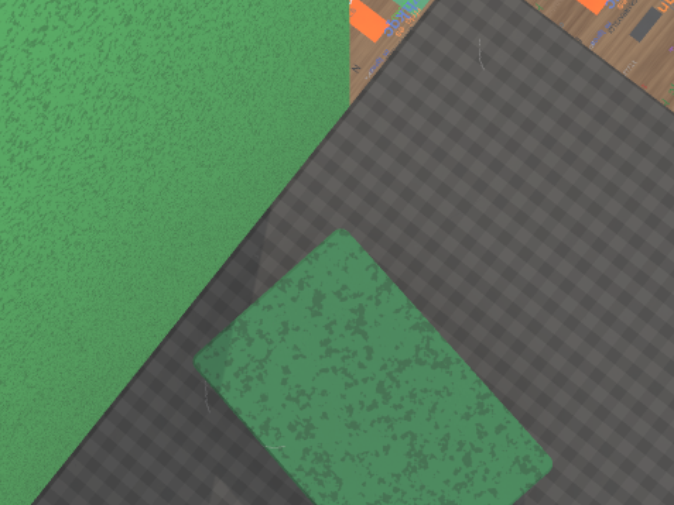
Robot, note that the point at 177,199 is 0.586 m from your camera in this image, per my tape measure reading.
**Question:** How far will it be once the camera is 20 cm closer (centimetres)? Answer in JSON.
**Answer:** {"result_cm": 38.6}

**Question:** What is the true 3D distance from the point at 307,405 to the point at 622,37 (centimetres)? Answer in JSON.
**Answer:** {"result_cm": 124.5}

